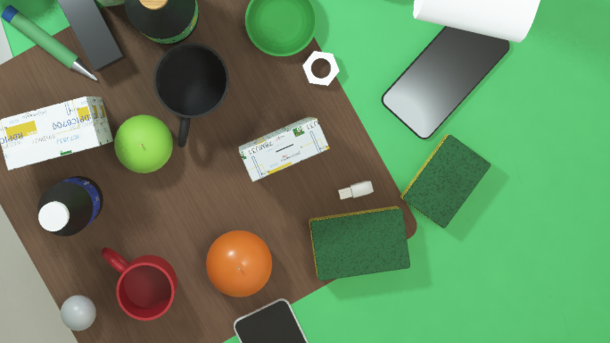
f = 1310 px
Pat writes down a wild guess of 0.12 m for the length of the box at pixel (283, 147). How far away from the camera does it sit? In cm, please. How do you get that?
Physical size ≈ 9.1 cm
Endpoints: (245, 164), (321, 131)
Size in the image = √((321 − 245)² + (164 − 131)²) = 83 px
Depth = focal length × physical size ÷ size in the image = 1310 × 9.1 ÷ 83 = 143.6 cm
